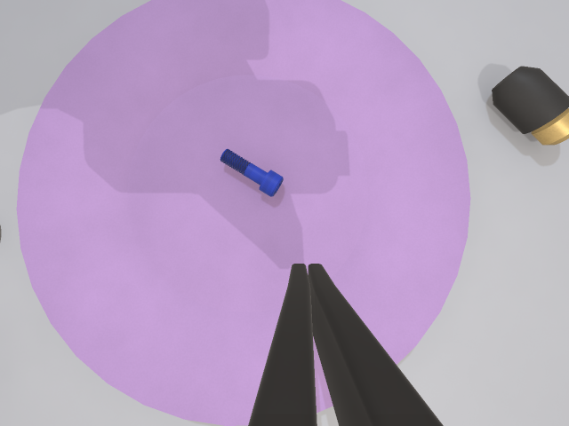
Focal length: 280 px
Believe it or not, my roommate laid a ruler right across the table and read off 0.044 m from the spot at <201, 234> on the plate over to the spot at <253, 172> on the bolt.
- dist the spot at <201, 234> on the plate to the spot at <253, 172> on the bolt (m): 0.044
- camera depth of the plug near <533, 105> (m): 0.141
